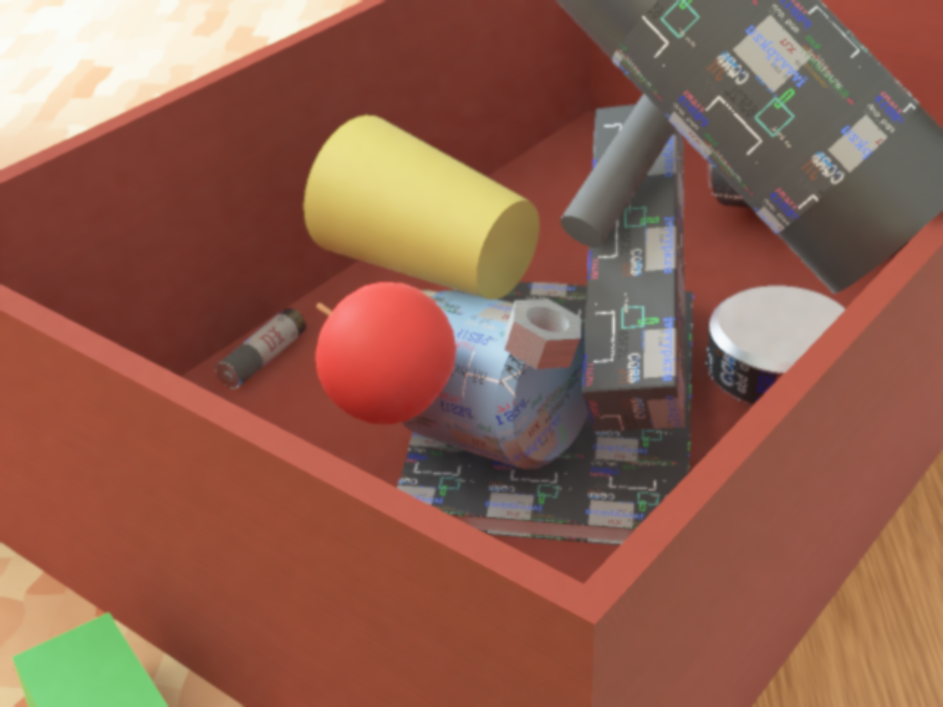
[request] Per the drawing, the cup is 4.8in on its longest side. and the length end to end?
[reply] The answer is 4.8in.
